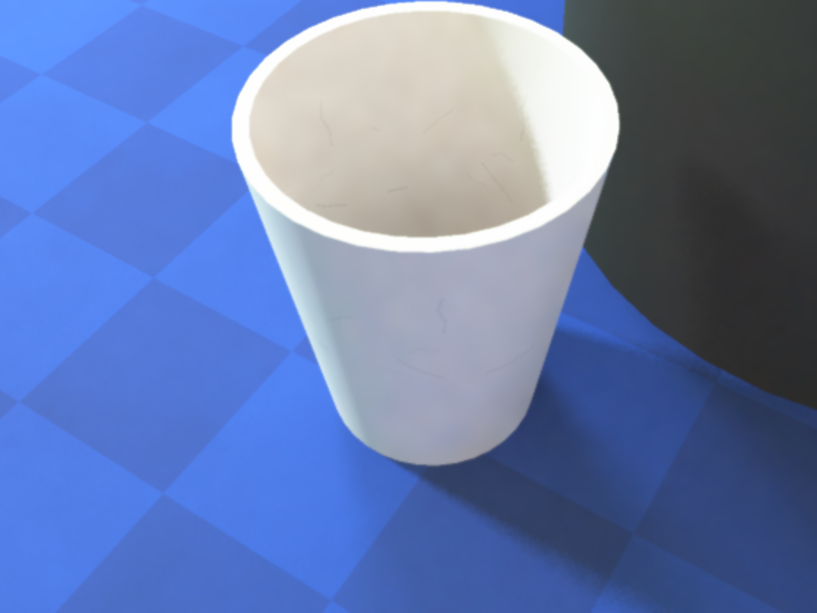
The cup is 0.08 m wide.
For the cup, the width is 0.08 m.
